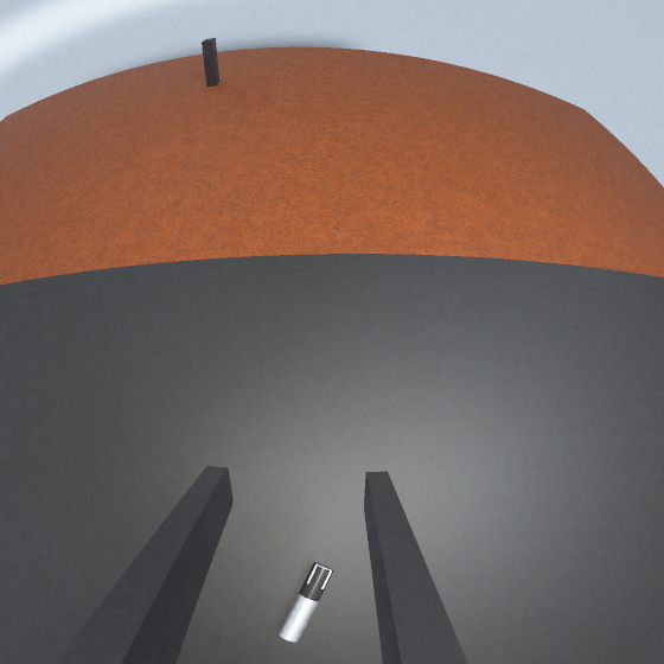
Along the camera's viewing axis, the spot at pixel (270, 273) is 0.224 m out.
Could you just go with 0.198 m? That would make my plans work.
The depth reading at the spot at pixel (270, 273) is 0.224 m.
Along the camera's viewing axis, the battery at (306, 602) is 0.12 m out.
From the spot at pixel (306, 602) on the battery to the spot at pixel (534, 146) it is 2.949 m.
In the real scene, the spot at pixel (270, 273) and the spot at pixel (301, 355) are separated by 0.066 m, point to point.
